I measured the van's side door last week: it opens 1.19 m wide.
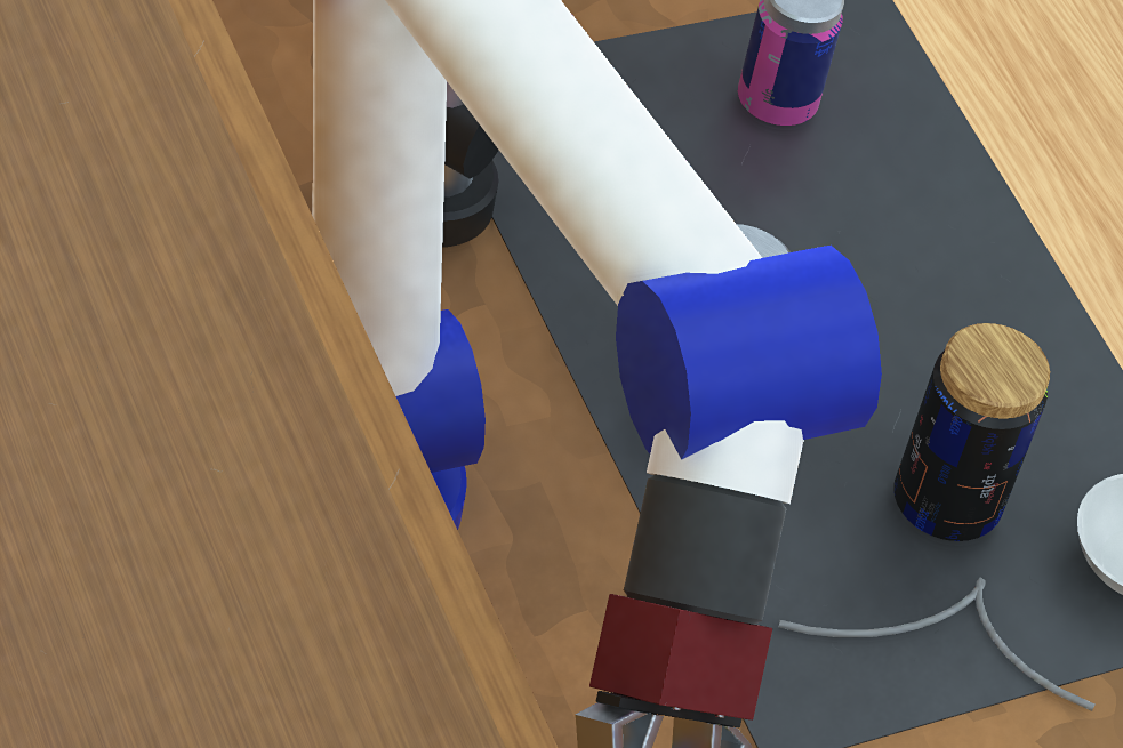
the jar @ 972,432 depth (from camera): 2.07 m
